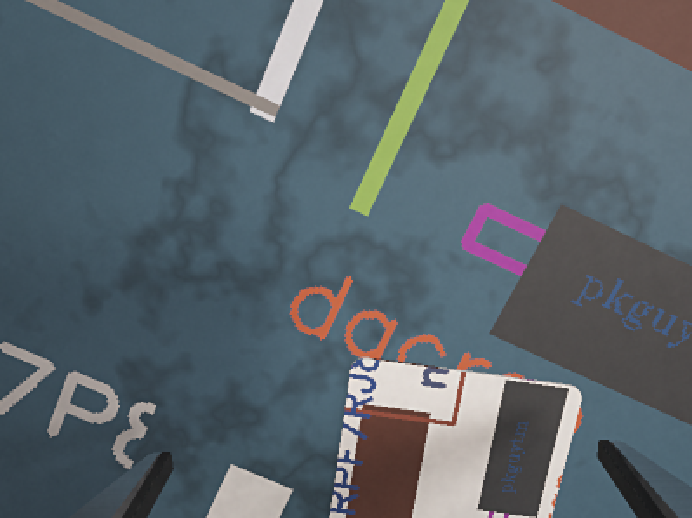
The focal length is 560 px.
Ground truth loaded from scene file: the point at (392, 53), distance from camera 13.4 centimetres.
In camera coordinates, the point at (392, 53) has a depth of 13.4 centimetres.
